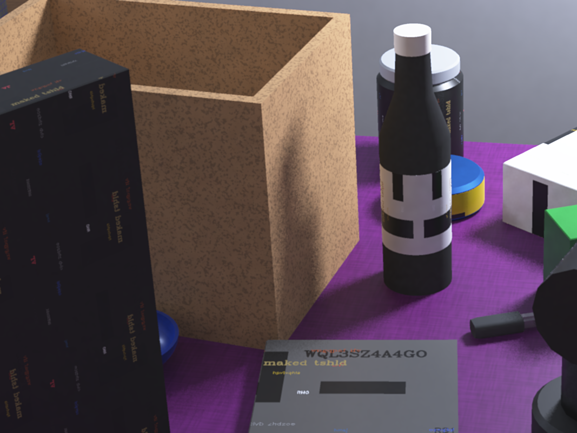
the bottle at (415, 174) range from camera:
125.2 cm
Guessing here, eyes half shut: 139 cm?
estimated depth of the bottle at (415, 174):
125.2 cm
